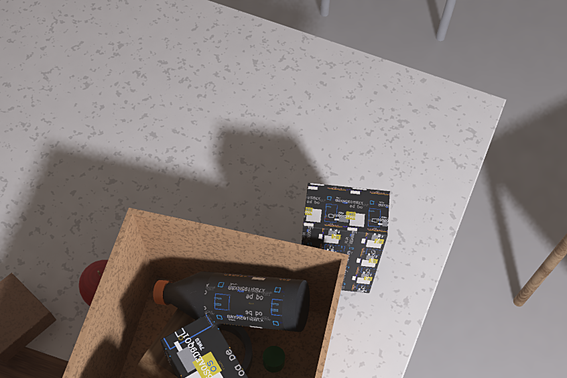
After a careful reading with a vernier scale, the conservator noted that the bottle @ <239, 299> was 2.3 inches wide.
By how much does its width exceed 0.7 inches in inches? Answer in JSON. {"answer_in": 1.6}
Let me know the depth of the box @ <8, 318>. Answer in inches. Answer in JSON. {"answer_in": 34.7}
